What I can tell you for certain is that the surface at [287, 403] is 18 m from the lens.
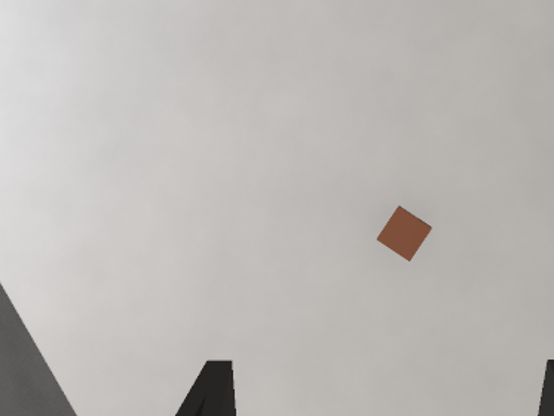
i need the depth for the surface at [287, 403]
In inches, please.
That 18 m doesn't fit this picture. I'd estimate 17.5 inches.
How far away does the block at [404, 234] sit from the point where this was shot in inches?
16 inches or so.
